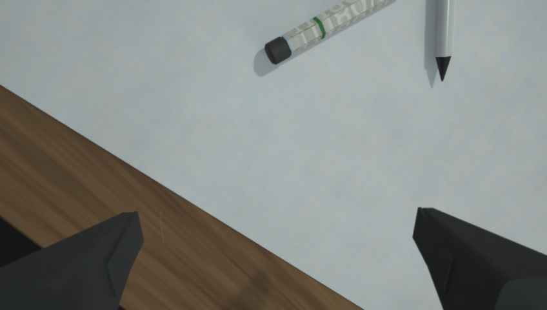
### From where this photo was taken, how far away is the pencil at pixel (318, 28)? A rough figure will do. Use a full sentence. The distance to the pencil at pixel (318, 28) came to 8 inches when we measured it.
The depth of the pencil at pixel (318, 28) is 8 inches.

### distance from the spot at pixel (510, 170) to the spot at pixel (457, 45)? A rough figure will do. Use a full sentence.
The vector from the spot at pixel (510, 170) to the spot at pixel (457, 45) has a length of 4 inches.

